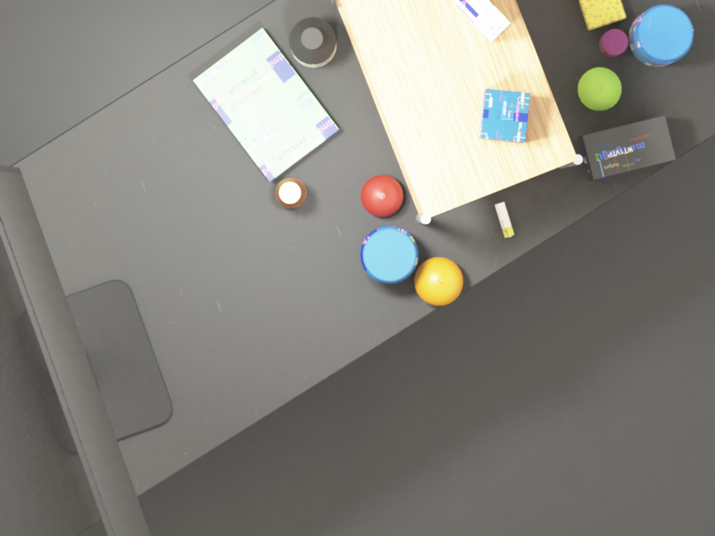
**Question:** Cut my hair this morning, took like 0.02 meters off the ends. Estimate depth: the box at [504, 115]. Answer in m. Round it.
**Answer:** 3.3 meters from the camera.

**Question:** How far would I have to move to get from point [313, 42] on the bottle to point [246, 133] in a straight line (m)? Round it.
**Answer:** Around 0.2 meters, point to point.

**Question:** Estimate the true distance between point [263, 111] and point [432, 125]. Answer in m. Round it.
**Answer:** Approximately 0.3 meters.

